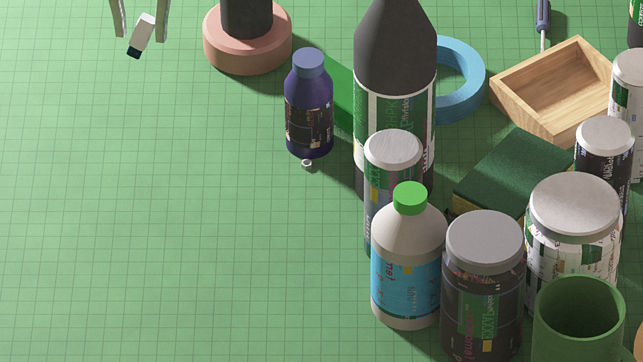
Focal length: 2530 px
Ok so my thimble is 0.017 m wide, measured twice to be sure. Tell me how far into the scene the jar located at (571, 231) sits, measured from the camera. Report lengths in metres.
around 2.19 m
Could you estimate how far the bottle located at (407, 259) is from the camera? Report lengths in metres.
around 2.22 m
